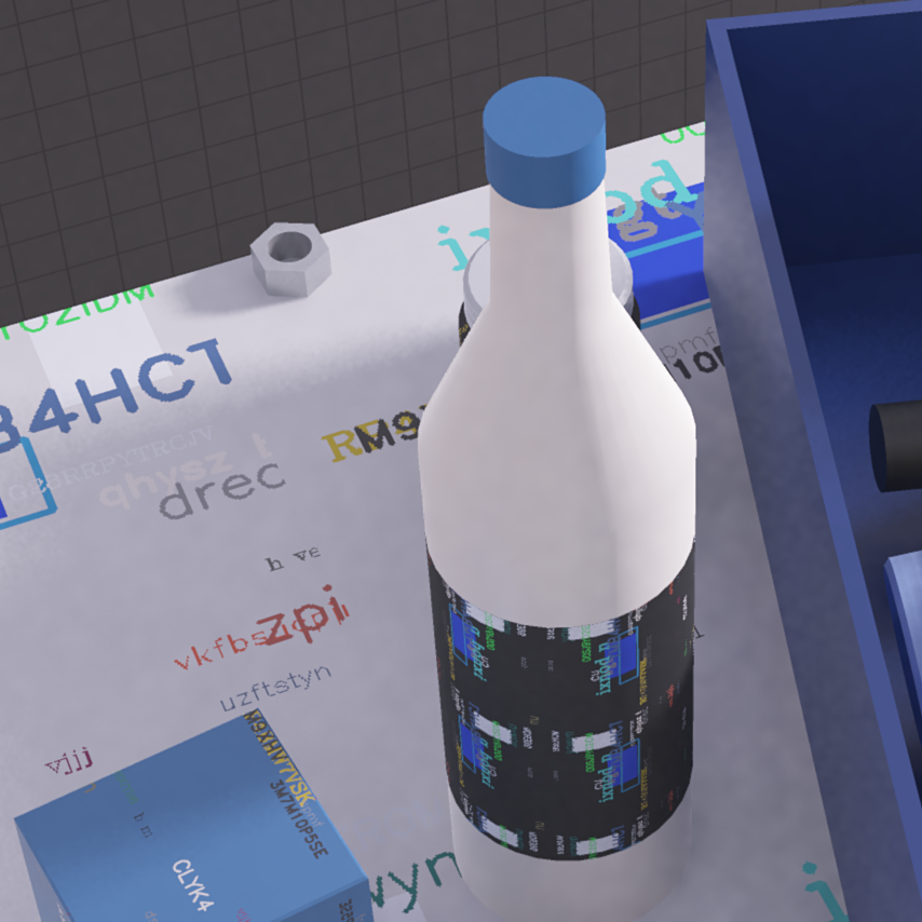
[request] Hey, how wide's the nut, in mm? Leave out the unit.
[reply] 29
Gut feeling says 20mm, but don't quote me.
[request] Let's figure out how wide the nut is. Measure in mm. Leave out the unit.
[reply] 29
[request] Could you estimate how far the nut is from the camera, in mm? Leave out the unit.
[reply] 1143
